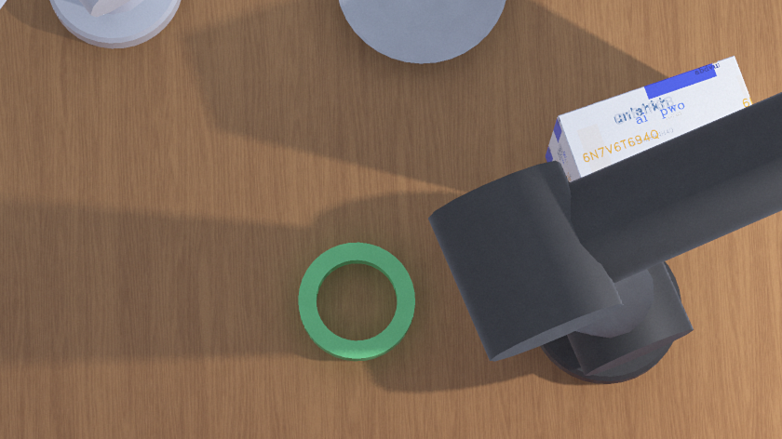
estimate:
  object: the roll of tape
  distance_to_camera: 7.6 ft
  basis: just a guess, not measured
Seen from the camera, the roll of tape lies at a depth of 10.3 ft.
